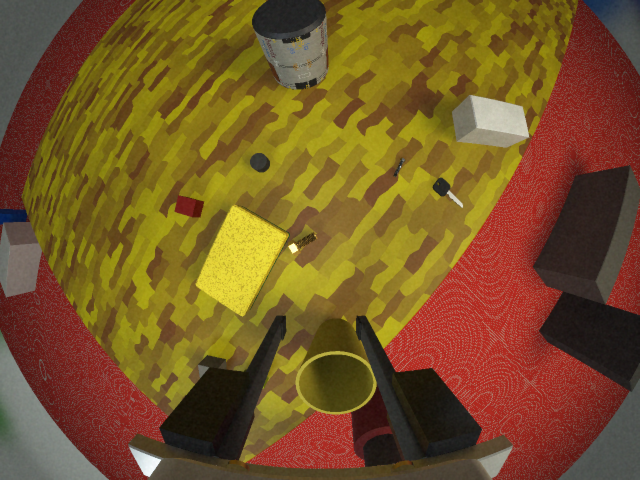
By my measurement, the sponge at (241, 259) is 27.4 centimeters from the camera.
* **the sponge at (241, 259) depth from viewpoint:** 27.4 centimeters
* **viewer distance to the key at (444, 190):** 28.1 centimeters
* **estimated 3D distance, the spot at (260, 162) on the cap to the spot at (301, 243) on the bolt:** 10.4 centimeters
